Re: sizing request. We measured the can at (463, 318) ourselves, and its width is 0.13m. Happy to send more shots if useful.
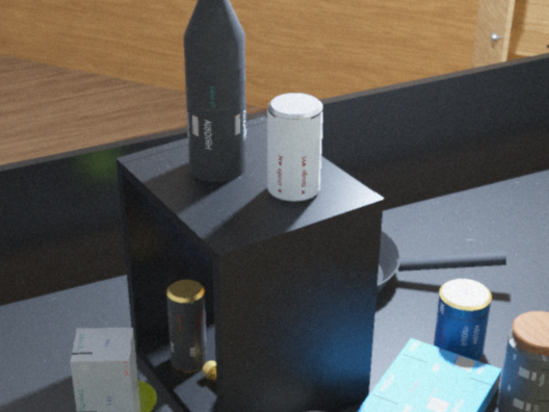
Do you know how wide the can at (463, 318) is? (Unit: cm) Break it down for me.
Physical span = 13.0 cm (from the question)
So the width is 13.0 cm.
